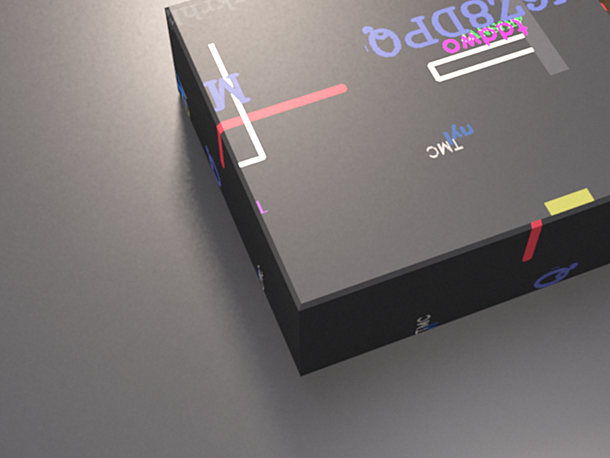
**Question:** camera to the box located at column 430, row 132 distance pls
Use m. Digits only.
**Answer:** 0.211

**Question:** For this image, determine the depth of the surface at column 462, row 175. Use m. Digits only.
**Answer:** 0.205

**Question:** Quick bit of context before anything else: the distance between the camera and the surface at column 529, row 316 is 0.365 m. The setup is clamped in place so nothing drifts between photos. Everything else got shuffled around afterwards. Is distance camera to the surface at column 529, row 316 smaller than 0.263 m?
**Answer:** no

